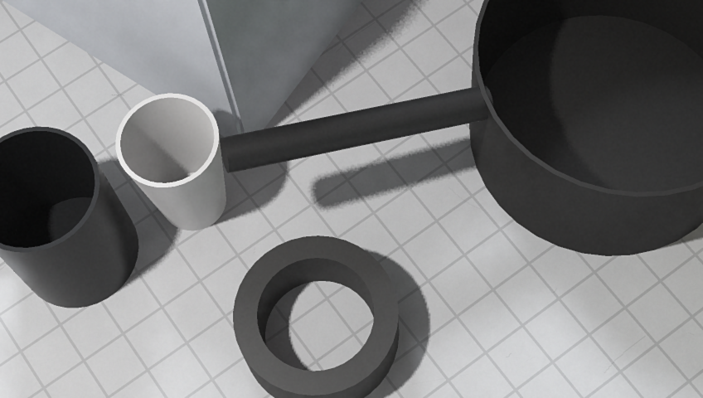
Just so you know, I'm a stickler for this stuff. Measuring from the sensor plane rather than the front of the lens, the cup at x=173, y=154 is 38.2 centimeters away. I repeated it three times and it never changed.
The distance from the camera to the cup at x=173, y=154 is 38.2 centimeters.
